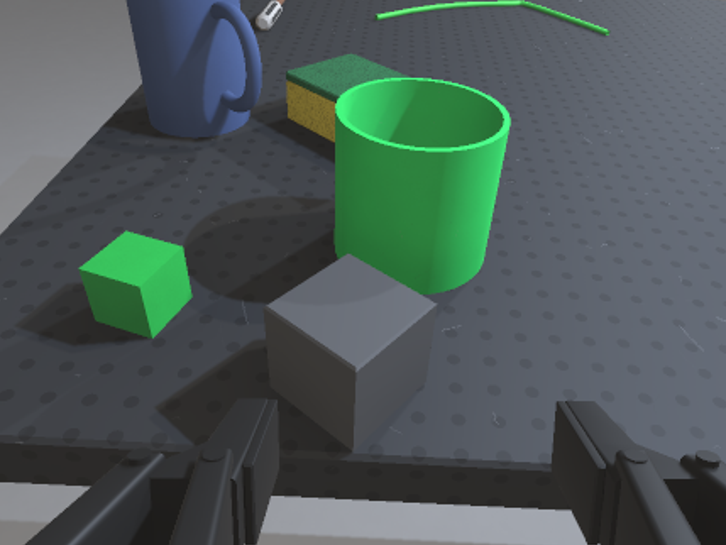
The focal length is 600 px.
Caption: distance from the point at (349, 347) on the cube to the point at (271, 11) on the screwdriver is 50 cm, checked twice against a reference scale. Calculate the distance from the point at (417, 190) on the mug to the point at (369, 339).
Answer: around 8 cm
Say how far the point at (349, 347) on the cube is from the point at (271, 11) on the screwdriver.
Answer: 50 cm
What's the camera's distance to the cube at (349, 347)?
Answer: around 20.3 cm
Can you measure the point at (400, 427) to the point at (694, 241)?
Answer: around 22.1 cm
